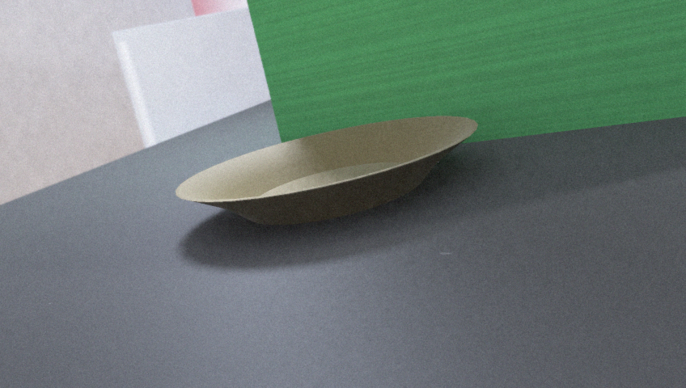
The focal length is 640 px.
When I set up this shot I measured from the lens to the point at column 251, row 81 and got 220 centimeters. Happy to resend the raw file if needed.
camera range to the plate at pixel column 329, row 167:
42.8 centimeters.
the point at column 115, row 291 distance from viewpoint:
28.9 centimeters.
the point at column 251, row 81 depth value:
220 centimeters.
